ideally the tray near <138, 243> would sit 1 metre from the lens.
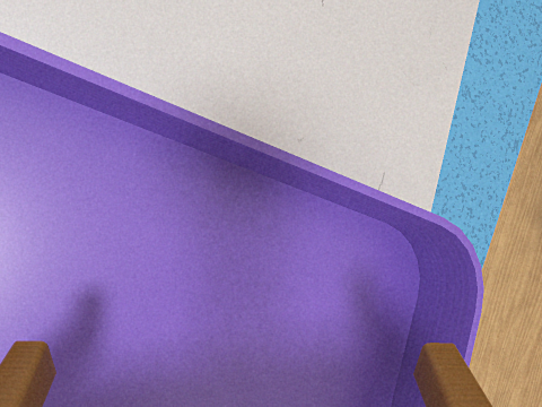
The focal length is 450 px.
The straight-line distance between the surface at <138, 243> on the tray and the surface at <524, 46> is 0.238 metres.
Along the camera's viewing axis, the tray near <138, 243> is 0.167 metres out.
